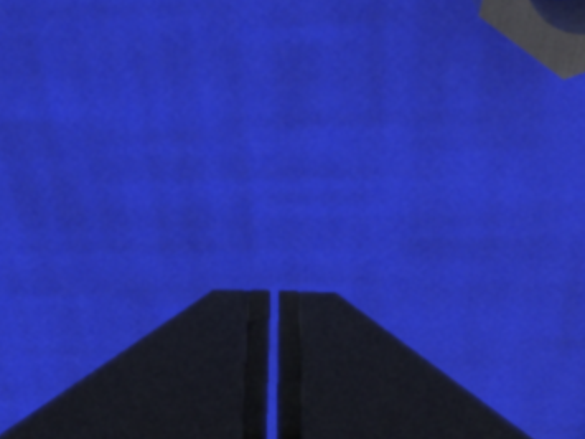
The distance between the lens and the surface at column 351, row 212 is 142 millimetres.
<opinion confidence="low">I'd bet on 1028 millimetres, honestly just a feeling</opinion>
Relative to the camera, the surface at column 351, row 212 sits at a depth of 142 millimetres.
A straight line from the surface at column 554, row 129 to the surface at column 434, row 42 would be 24 millimetres long.
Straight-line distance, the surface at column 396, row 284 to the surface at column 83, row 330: 58 millimetres.
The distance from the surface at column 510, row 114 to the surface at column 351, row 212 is 30 millimetres.
